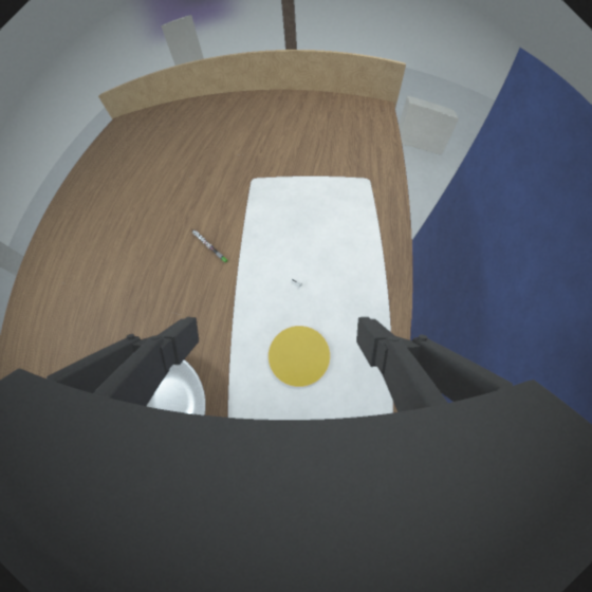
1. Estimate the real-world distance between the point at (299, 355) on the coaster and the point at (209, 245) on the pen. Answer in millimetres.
250
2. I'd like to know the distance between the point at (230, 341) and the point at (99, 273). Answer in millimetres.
363
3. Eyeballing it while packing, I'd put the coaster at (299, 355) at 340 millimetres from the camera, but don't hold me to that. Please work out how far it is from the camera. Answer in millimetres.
357
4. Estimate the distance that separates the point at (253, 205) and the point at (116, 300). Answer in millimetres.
336
